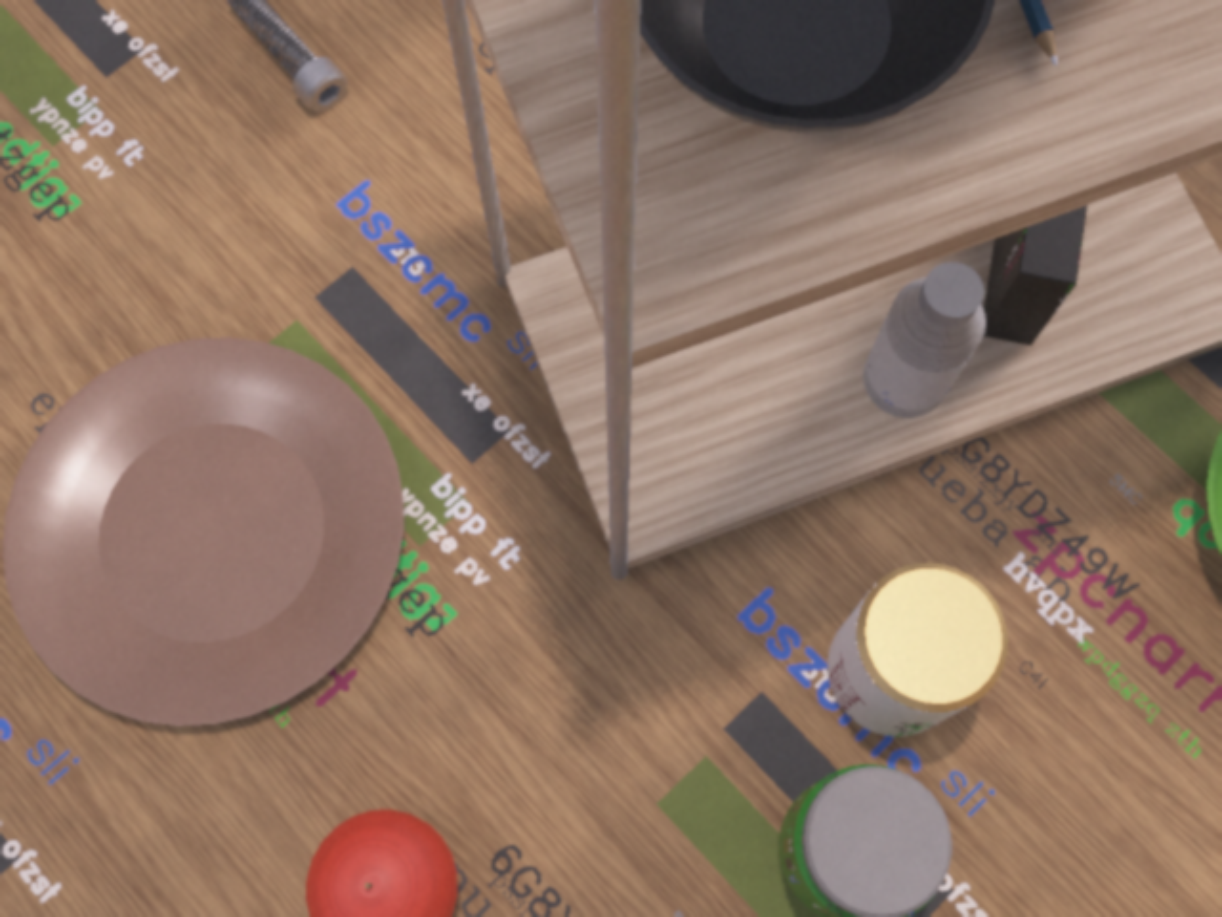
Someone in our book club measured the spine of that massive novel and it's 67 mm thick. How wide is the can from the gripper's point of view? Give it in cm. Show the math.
Depth: about 69.2 cm
Endpoints: (863, 597), (969, 704)
Size in pixels = sqrt((969 - 863)^2 + (704 - 597)^2) = 151 px
Focal length: about 1420 px
Real size = depth * size in pixels / focal length = 69.2 * 151 / 1420 = 7.4 cm
